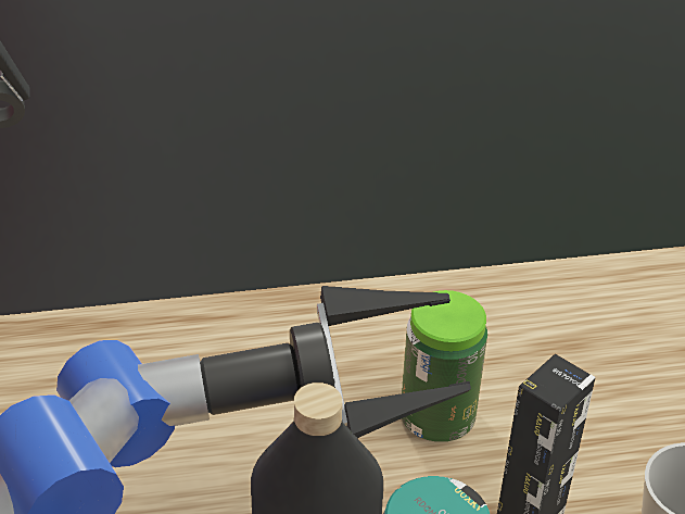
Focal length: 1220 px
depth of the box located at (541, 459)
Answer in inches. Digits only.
37

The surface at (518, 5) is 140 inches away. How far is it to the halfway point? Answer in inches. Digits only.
70

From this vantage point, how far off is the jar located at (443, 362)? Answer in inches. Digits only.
41.9

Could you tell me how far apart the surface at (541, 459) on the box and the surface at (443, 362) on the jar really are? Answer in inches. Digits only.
5.9

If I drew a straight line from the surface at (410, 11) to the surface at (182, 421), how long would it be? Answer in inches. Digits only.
107.4

